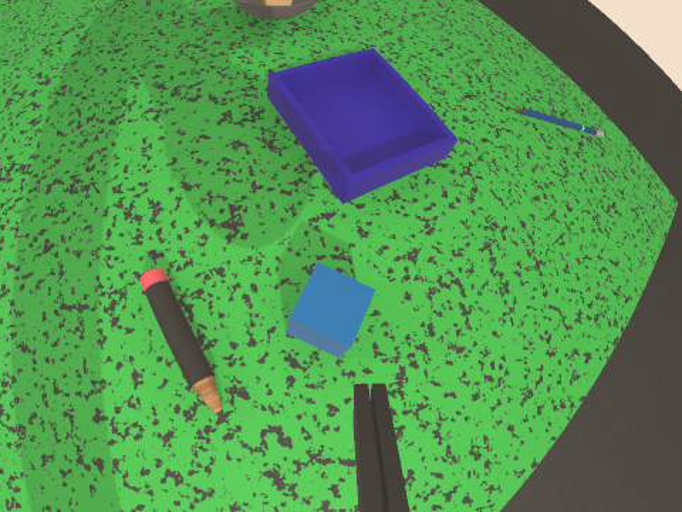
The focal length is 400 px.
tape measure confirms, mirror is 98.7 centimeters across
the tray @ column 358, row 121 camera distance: 30 centimeters
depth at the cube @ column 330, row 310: 20.1 centimeters
